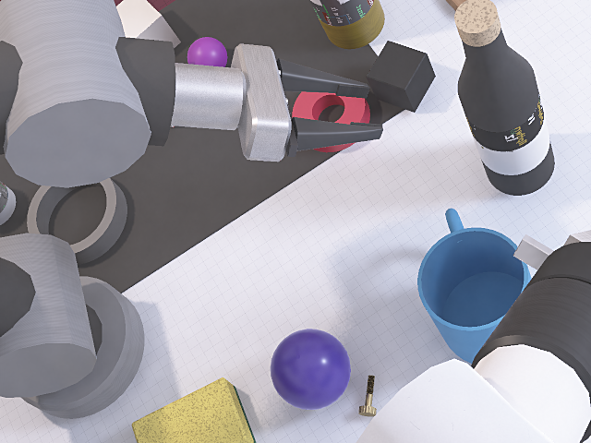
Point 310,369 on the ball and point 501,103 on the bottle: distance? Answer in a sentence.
Point 310,369 on the ball and point 501,103 on the bottle are 0.26 meters apart.
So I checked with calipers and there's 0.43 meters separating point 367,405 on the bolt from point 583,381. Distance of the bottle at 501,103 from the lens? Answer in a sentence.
Relative to the camera, the bottle at 501,103 sits at a depth of 0.83 meters.
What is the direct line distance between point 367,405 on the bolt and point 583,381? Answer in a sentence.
Measured point to point, point 367,405 on the bolt and point 583,381 are 0.43 meters apart.
